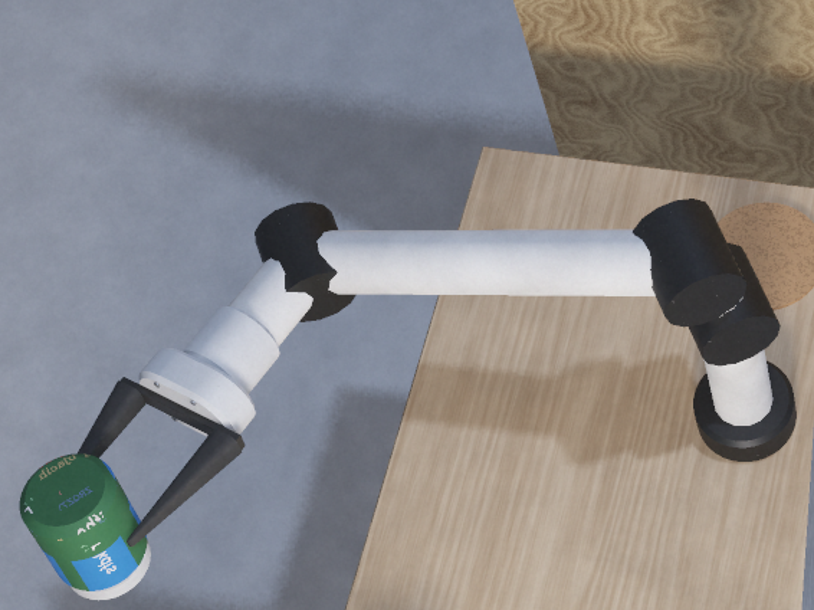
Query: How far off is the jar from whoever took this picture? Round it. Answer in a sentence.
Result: In camera coordinates, the jar has a depth of 1.5 m.
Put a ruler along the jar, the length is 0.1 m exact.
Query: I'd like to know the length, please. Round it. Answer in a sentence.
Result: The true length of the jar, not its pixel size, is 0.1 m.
